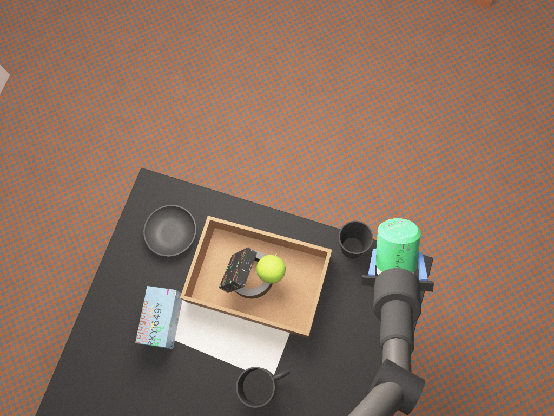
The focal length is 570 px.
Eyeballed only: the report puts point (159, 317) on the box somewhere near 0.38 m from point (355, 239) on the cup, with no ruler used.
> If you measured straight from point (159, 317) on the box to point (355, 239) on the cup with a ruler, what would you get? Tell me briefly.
roughly 0.493 m
